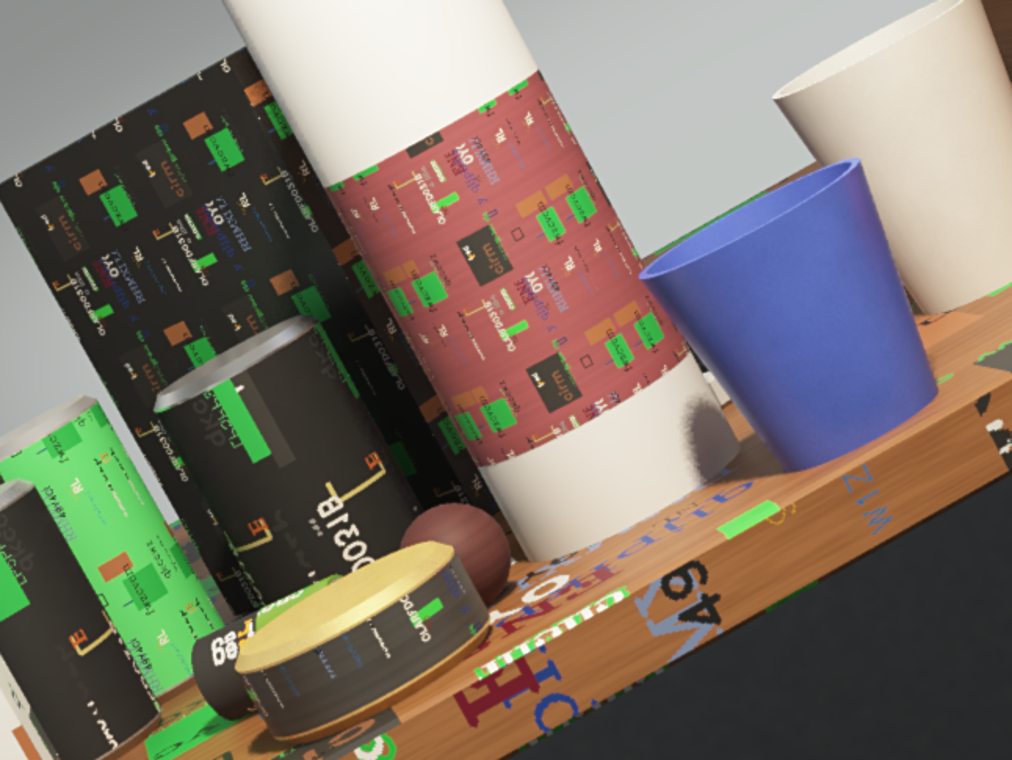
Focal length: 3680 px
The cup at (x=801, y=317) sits 1.2 m from the camera.
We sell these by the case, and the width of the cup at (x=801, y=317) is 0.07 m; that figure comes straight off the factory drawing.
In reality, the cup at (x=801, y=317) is 0.07 m wide.
